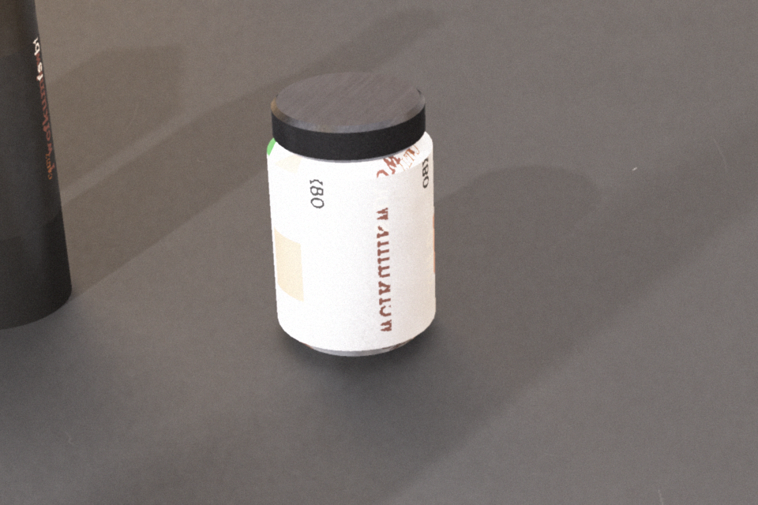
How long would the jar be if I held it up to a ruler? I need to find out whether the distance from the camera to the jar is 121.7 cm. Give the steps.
Distance ≈ 64.8 cm
Endpoints: (345, 73), (361, 355)
Span in the image = √((361 − 345)² + (355 − 73)²) = 282 px
Focal length ≈ 1660 px
Actual span = distance × span in the image ÷ focal length = 64.8 × 282 ÷ 1660 = 11.0 cm
